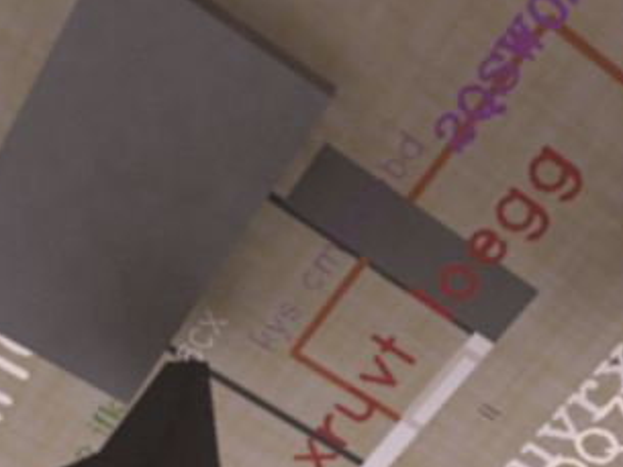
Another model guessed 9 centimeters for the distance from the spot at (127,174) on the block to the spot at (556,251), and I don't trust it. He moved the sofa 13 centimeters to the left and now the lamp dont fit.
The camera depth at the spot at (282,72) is 10.7 centimeters.
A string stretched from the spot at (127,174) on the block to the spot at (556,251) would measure 8.6 centimeters.
